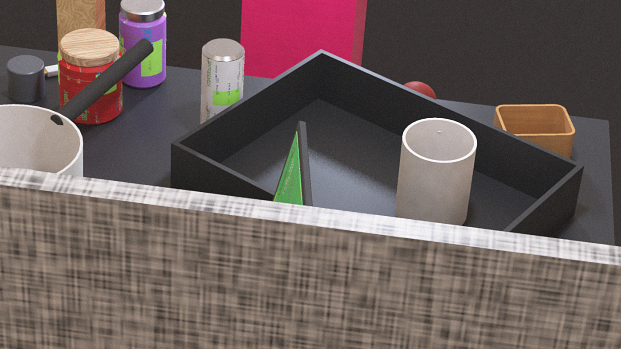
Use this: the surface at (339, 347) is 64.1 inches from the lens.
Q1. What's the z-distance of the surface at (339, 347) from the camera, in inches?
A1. 64.1 inches.

